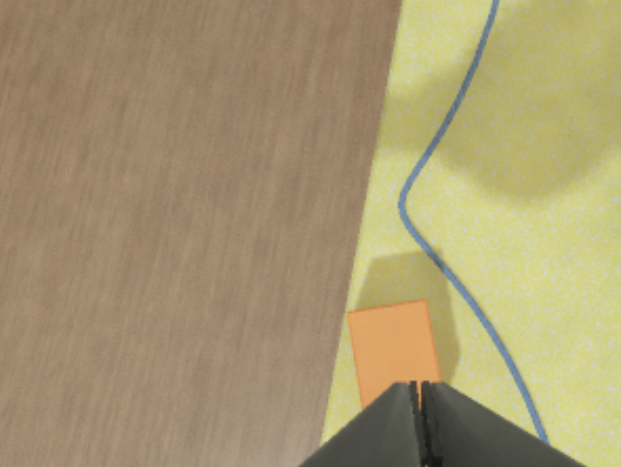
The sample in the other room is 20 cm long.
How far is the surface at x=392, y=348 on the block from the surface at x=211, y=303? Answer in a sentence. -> It comes to 101.4 cm.
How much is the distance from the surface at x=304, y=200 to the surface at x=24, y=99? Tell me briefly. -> Roughly 64.3 cm in a straight line.
